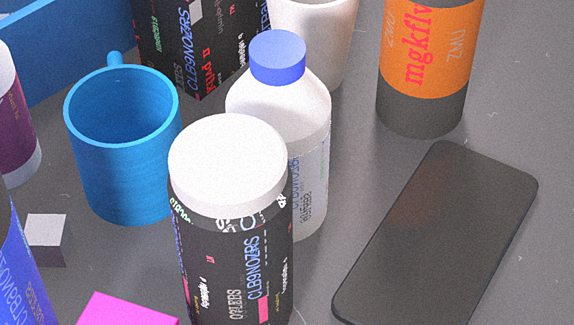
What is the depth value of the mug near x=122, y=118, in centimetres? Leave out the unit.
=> 60.3
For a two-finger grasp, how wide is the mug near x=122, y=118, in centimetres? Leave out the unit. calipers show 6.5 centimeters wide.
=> 6.5
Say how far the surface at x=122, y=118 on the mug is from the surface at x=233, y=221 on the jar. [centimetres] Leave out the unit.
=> 19.3
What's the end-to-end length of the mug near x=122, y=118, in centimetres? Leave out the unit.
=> 10.8
